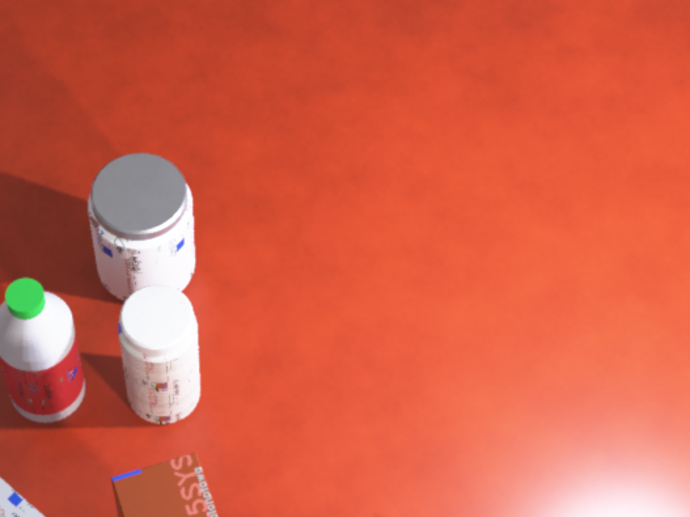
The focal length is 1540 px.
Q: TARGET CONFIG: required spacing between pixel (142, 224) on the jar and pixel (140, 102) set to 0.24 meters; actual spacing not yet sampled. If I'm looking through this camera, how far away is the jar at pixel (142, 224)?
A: About 1.27 meters
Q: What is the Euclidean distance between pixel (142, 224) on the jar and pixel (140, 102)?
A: About 0.25 meters
